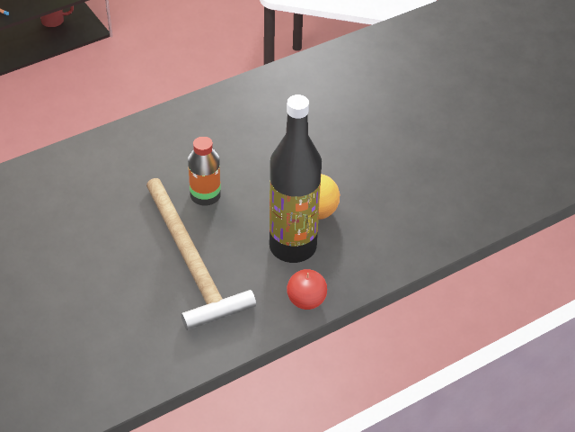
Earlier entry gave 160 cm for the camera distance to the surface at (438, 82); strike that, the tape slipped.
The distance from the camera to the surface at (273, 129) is 192 cm.
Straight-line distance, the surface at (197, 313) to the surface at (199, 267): 9 cm.
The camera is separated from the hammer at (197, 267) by 167 cm.
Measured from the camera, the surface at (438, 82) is 201 cm away.
